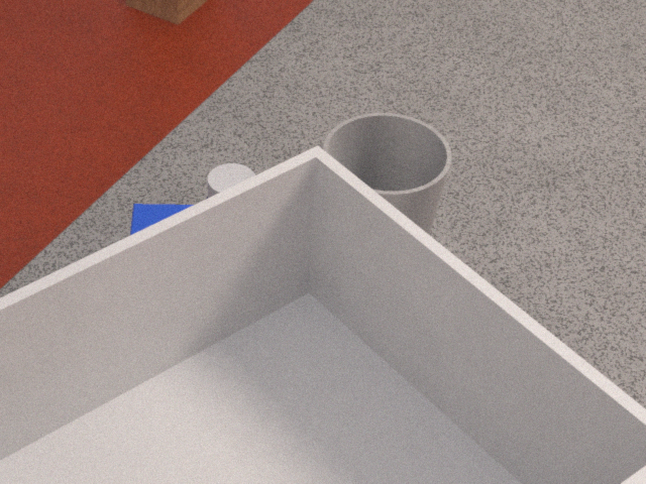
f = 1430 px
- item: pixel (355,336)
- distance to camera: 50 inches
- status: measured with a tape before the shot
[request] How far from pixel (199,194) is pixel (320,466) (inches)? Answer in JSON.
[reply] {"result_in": 14.1}
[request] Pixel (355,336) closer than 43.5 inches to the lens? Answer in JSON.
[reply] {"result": false}
